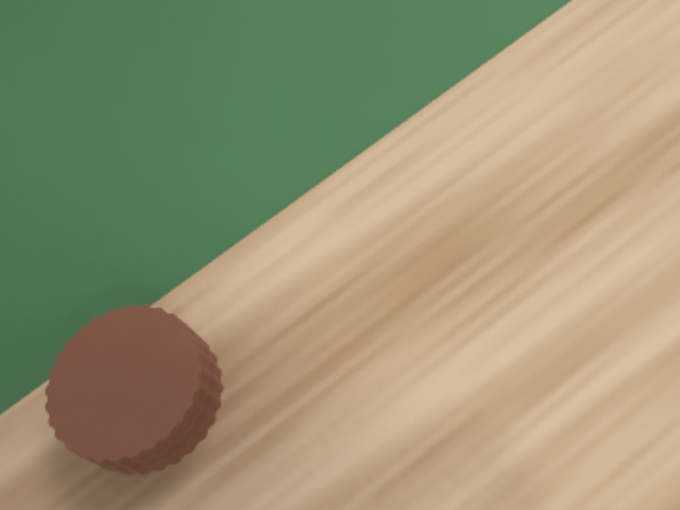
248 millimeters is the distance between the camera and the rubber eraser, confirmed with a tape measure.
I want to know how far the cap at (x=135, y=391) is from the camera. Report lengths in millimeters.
The camera is separated from the cap at (x=135, y=391) by 196 millimeters.
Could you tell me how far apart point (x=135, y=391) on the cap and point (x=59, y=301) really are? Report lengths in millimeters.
The Euclidean distance from point (x=135, y=391) on the cap to point (x=59, y=301) measures 47 millimeters.
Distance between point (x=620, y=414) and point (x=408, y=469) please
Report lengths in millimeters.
As the crow flies, point (x=620, y=414) to point (x=408, y=469) is 47 millimeters.
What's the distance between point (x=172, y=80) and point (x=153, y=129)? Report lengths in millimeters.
A straight line from point (x=172, y=80) to point (x=153, y=129) would be 17 millimeters long.
